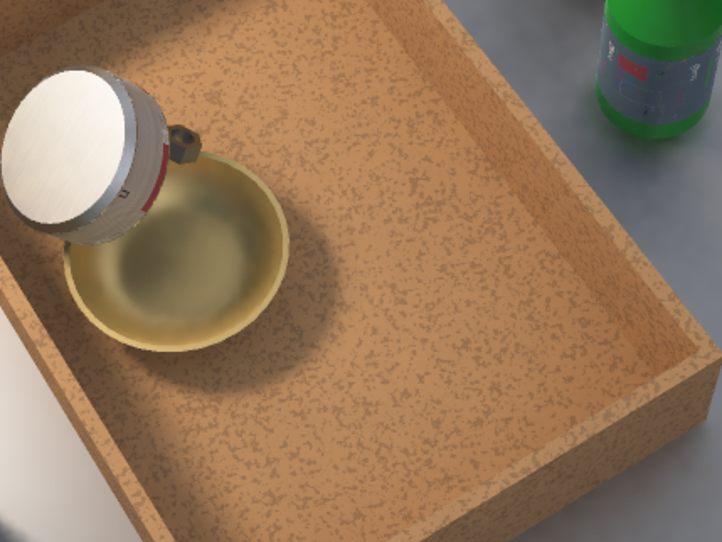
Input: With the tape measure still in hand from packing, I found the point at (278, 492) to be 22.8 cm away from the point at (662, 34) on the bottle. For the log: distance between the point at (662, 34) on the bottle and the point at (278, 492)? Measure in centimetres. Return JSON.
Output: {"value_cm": 22.8}
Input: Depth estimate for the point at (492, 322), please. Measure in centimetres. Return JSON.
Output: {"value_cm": 82.8}
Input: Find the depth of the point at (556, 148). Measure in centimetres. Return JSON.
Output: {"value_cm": 79.6}
